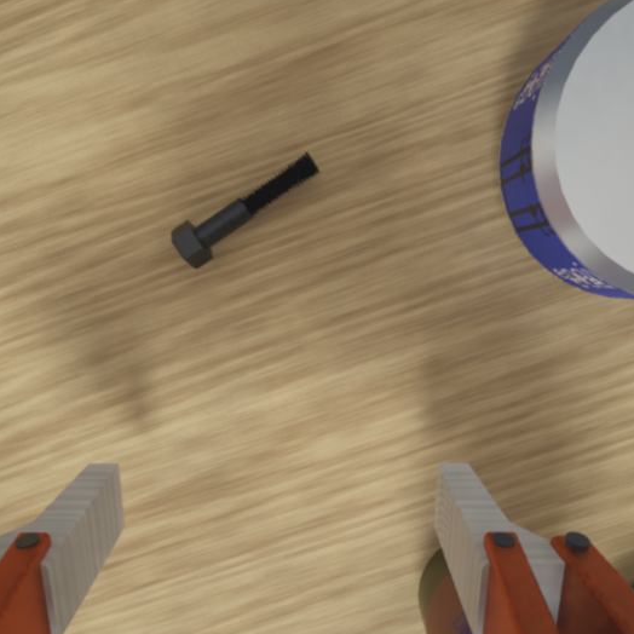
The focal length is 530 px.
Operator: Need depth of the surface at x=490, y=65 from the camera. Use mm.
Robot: about 167 millimetres
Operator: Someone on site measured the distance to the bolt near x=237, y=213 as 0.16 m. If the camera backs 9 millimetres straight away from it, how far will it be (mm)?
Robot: 169 millimetres
